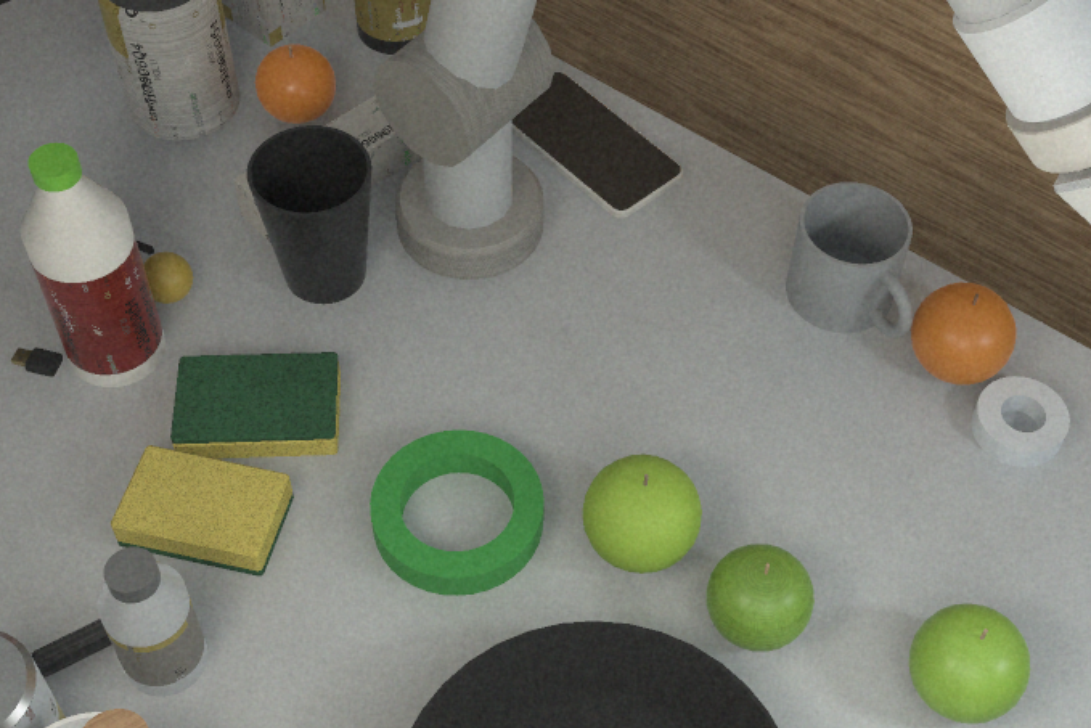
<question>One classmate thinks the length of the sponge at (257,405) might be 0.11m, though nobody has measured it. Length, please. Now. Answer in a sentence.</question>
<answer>Along its longest axis, the sponge at (257,405) measures 0.113m.</answer>
